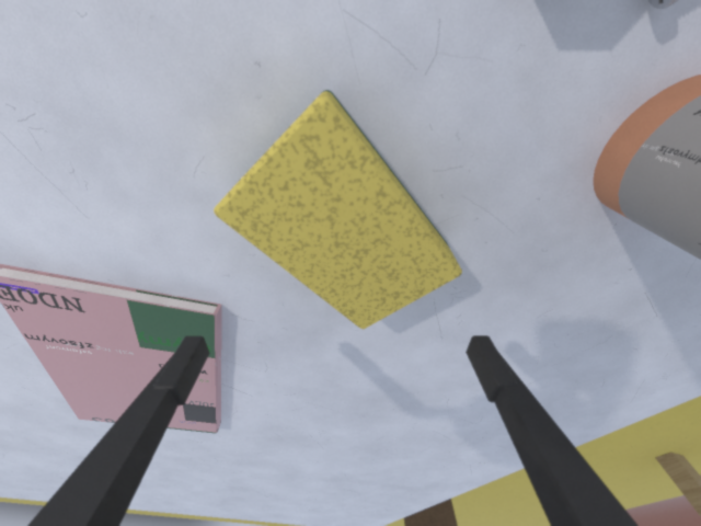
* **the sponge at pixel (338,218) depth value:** 10.8 cm
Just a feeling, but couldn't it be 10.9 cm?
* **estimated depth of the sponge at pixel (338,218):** 10.8 cm
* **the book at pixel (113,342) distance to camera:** 17.9 cm
